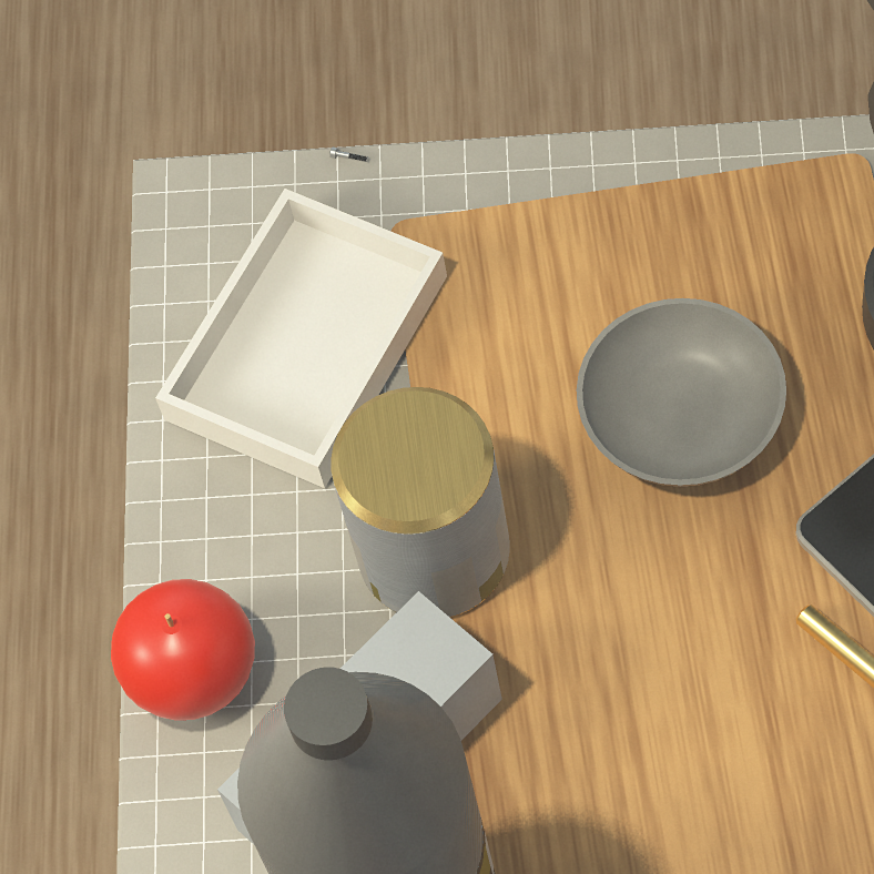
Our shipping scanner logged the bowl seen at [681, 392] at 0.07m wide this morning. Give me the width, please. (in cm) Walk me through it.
True size ≈ 7.0 cm (as stated)
Answer: 7.0 cm
